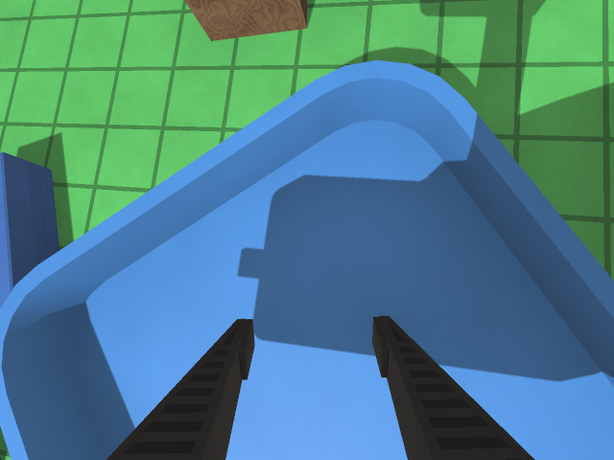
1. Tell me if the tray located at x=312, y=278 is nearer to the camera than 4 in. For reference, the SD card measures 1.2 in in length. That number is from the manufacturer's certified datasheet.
no
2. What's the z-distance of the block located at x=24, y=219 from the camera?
Along the camera's viewing axis, the block located at x=24, y=219 is 6 in out.
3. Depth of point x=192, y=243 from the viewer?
The camera sees point x=192, y=243 at a depth of 6 in.
